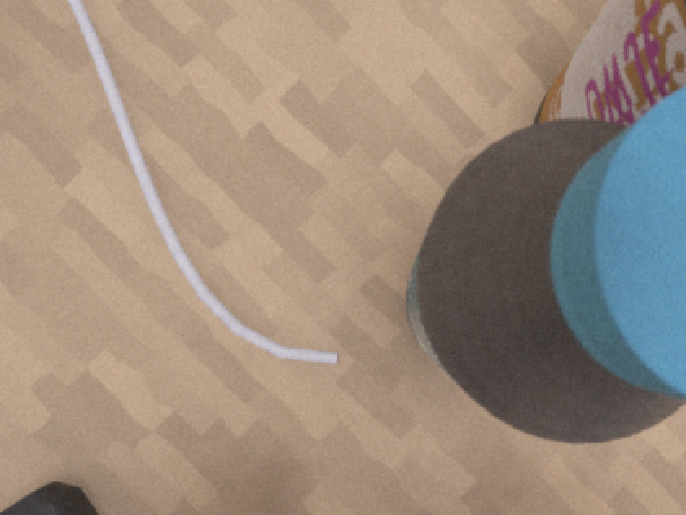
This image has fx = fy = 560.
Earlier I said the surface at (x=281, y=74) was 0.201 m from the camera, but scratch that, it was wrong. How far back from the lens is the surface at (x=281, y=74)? 0.202 m
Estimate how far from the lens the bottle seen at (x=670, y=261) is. 0.043 m
